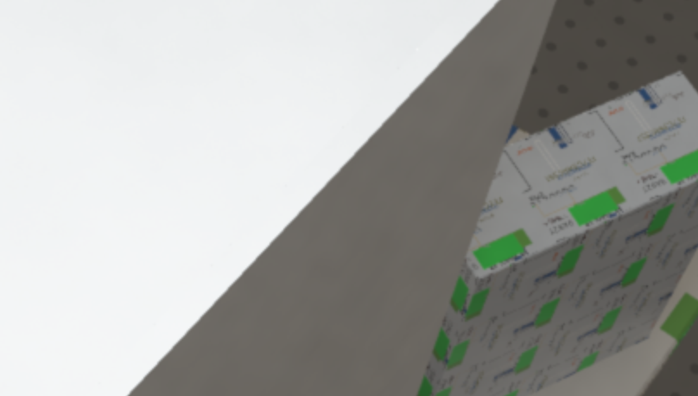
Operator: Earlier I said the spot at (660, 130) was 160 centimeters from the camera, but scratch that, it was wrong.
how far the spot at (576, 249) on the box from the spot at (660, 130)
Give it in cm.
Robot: about 7.9 centimeters
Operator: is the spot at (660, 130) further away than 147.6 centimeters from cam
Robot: no
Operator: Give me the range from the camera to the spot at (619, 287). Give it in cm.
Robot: about 107 centimeters
